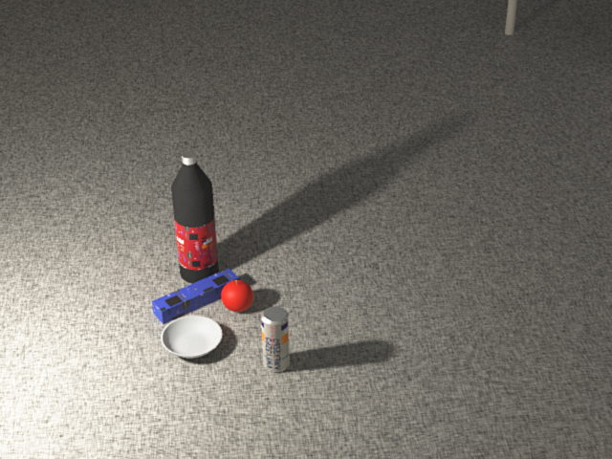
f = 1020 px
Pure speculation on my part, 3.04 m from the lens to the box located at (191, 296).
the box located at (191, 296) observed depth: 2.18 m.
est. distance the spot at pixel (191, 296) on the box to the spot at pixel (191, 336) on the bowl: 0.1 m.
